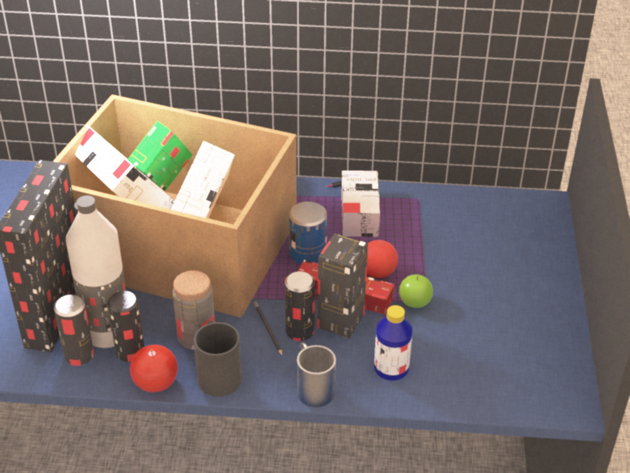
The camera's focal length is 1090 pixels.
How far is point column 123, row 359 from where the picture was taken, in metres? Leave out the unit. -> 1.97
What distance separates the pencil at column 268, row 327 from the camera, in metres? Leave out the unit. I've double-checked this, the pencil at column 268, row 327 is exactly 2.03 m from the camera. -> 2.03
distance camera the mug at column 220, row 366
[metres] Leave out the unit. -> 1.86
